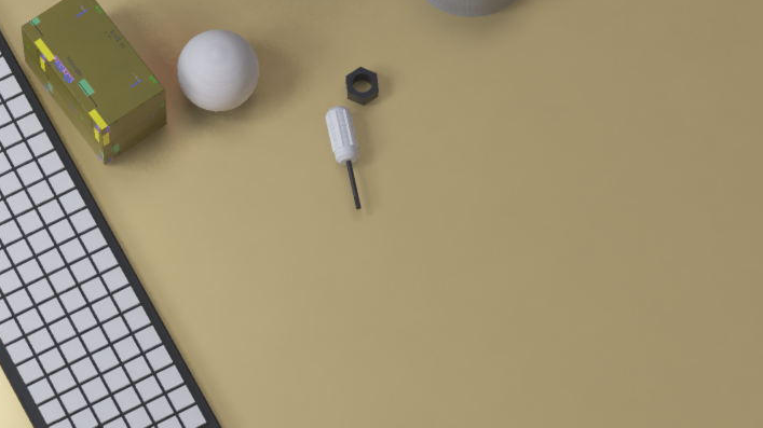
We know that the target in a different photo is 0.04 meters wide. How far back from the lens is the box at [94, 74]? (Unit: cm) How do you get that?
True span ~ 13.1 cm
Endpoints: (45, 10), (143, 138)
Span in the image = sqrt((143 - 45)**2 + (138 - 10)**2) = 161 px
Focal length ~ 4070 px
Depth = focal length * true span / span in the image = 4070 * 13.1 / 161 = 331.2 cm
